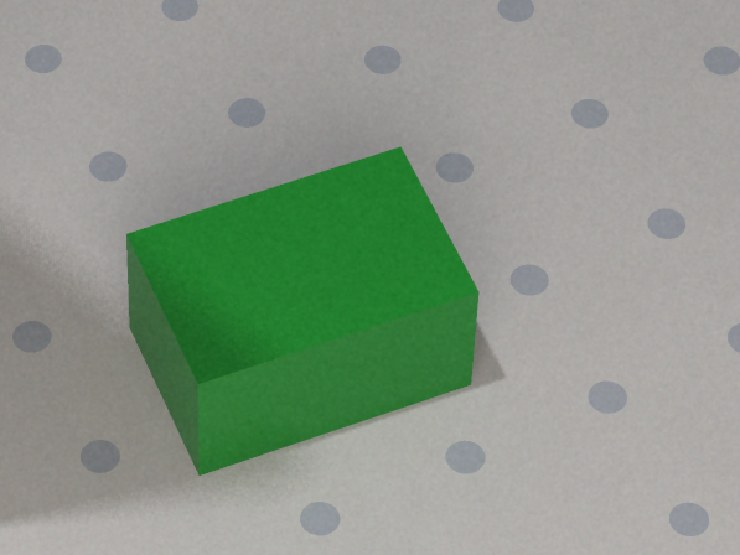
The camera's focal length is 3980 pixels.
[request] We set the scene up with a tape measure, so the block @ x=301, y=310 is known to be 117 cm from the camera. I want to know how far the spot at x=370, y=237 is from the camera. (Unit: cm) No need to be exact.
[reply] 119 cm
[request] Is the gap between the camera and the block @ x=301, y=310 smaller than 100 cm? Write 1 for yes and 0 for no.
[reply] 0
